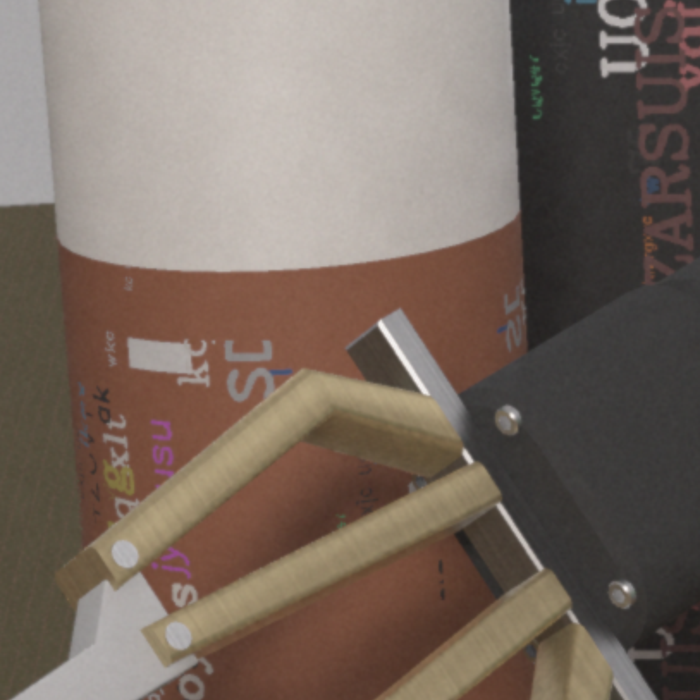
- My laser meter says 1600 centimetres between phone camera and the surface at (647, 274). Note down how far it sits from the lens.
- That 1600 centimetres doesn't fit this picture. I'd estimate 88.7 centimetres.
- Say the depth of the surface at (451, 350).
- about 77.5 centimetres
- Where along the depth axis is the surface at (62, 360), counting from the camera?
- about 452.4 centimetres
